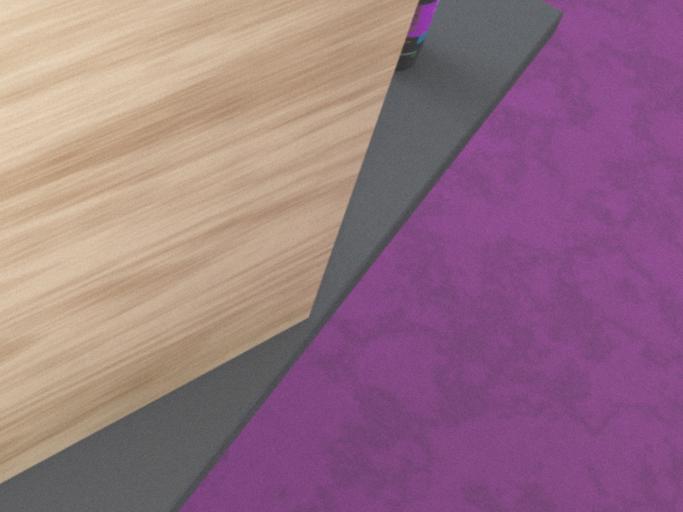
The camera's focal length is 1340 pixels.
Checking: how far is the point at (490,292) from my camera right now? Approx. 1.826 metres
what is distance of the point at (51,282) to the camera Approx. 0.691 metres
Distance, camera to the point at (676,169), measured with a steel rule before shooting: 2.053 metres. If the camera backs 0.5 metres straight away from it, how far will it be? 2.553 metres
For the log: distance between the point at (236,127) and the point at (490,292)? Approx. 1.164 metres
